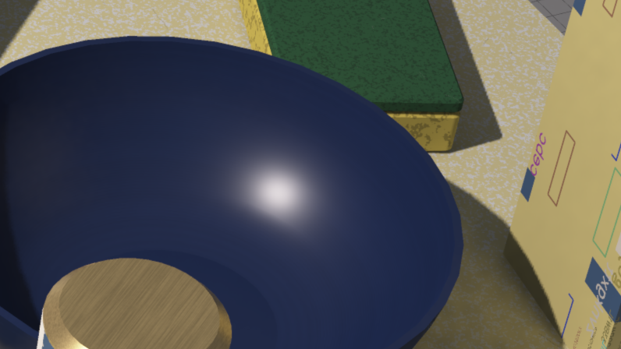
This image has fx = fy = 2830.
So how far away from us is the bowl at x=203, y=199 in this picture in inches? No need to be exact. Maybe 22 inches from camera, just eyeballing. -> 40
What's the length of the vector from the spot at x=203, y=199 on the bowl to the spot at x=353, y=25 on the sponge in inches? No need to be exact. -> 5
